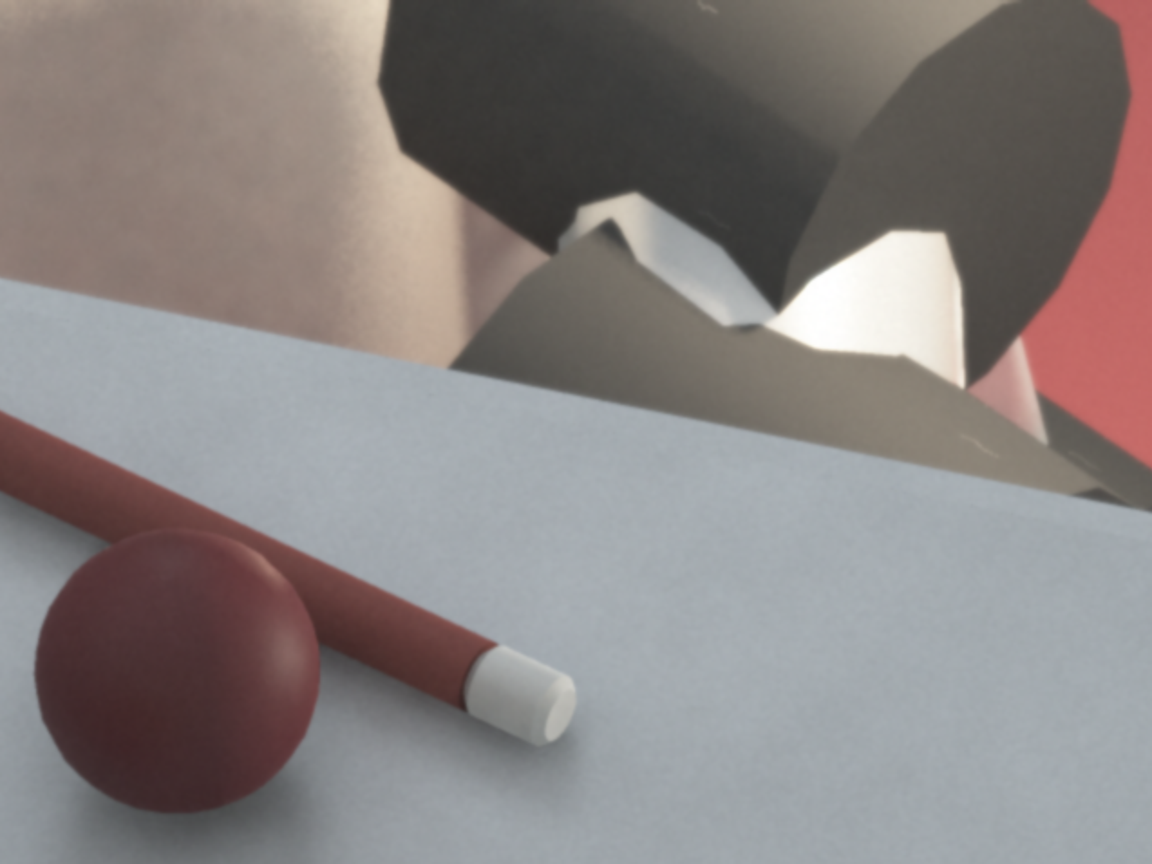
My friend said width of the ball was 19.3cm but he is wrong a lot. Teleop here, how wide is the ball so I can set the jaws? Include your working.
Depth ≈ 60.5 cm
Edge pixels: (35, 670), (319, 670)
Apparent span = 319 - 35 = 284 px
Focal length ≈ 6330 px
Actual span = depth · apparent span / focal length = 60.5 · 284 / 6330 = 2.7 cm
